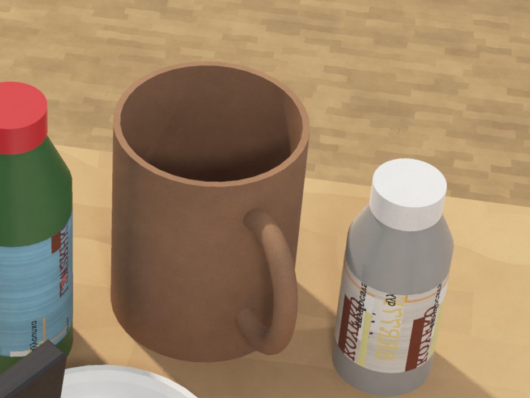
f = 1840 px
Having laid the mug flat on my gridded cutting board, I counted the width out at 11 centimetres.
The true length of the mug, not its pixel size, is 18 centimetres.
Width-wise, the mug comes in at 11 centimetres.
